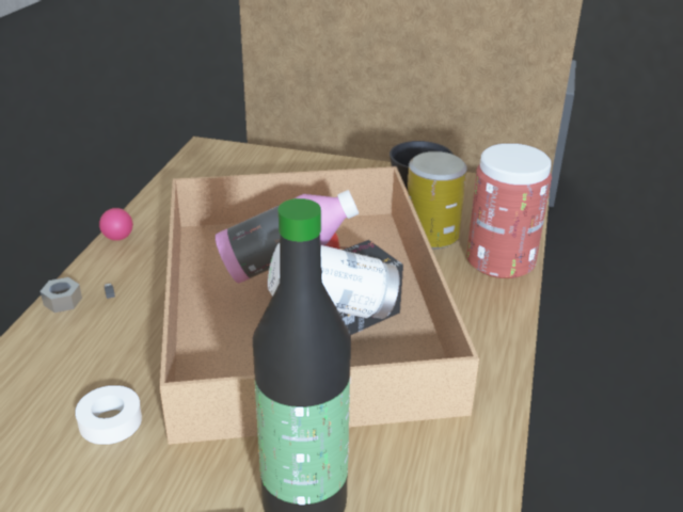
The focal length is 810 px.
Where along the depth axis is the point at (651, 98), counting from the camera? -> 3.64 metres
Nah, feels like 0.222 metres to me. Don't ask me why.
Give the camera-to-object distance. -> 3.64 metres
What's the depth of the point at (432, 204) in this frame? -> 1.025 metres
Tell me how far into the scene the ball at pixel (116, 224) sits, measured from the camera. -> 1.046 metres
